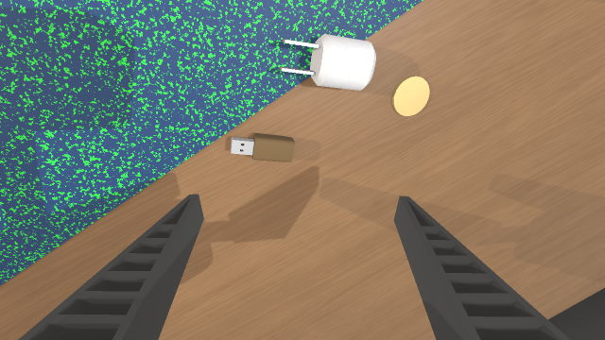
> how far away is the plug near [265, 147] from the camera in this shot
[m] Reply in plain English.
That's 0.163 metres.
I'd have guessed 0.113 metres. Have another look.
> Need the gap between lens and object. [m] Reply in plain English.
It's 0.163 metres away.
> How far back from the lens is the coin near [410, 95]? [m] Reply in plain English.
About 0.182 metres from the camera.
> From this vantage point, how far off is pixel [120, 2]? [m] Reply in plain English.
About 0.127 metres.
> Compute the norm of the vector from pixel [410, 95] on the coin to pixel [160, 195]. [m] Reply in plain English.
About 0.162 metres.
